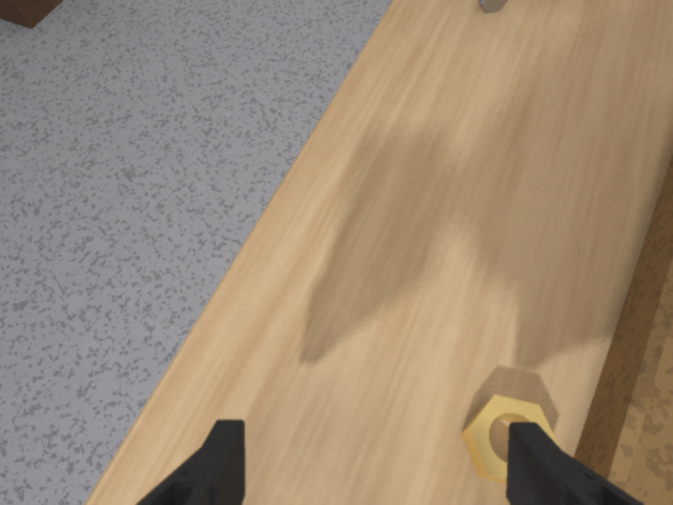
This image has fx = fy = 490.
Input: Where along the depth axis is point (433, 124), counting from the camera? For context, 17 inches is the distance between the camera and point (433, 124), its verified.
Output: 17 inches
